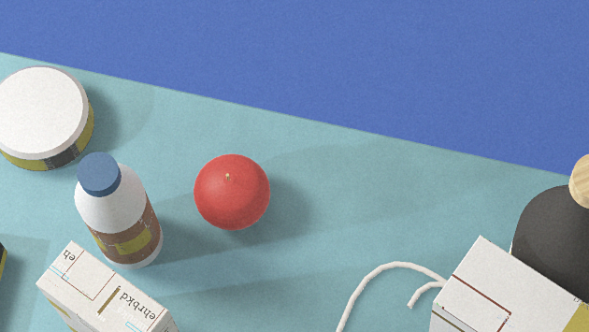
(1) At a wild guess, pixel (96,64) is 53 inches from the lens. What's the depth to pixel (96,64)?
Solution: 82.7 inches
